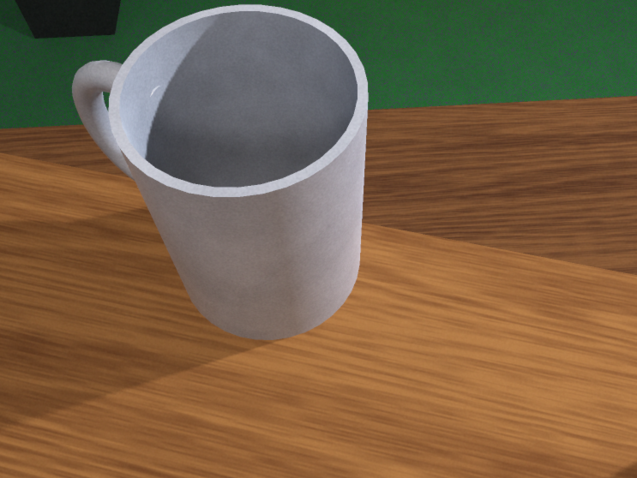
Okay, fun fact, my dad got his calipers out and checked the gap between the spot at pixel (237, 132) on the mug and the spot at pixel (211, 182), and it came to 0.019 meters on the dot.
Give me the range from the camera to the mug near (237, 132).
0.178 meters.
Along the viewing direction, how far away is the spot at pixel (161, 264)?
0.192 meters.
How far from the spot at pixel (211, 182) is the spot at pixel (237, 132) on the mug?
0.019 meters.
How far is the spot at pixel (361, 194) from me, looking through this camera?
0.152 meters.
